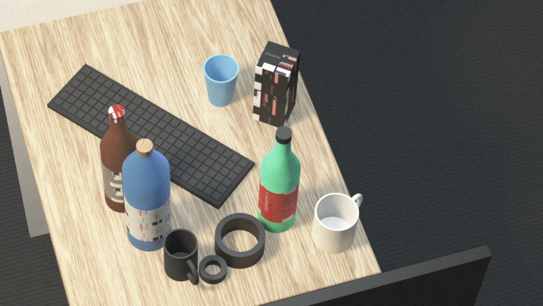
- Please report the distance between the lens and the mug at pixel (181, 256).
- 280 centimeters
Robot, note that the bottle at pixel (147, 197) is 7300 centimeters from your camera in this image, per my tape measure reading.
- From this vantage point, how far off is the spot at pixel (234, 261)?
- 277 centimeters
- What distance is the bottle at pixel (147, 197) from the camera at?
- I think there's been a mix-up: it looks like 264 centimeters, not 7300 centimeters.
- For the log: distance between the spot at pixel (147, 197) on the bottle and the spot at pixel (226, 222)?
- 22 centimeters
